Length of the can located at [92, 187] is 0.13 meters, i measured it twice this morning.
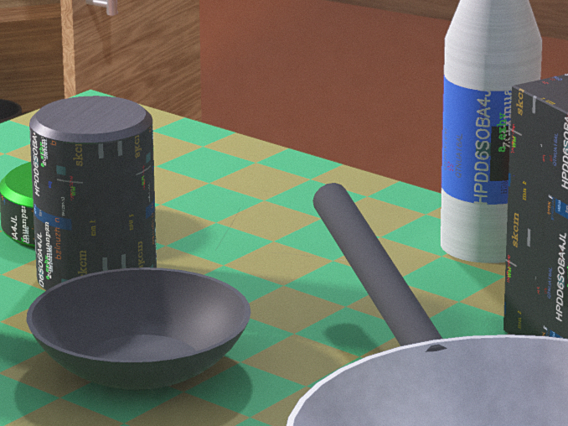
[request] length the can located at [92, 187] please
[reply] 0.13 meters
